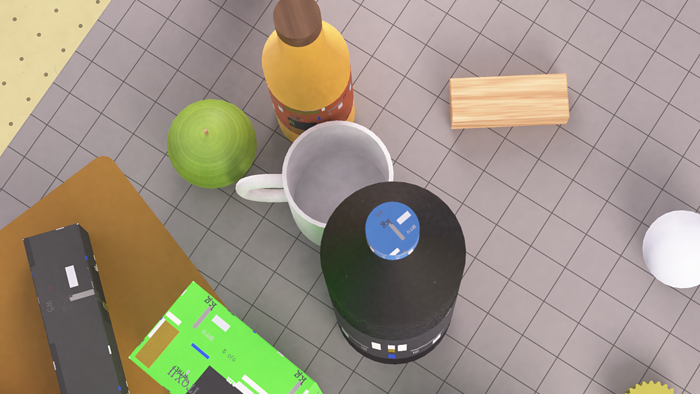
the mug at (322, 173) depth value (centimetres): 117.8
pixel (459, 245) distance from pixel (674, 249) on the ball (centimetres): 24.7
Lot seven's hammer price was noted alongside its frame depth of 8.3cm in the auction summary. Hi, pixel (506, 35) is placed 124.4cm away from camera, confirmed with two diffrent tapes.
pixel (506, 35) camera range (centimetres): 124.4
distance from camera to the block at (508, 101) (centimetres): 120.7
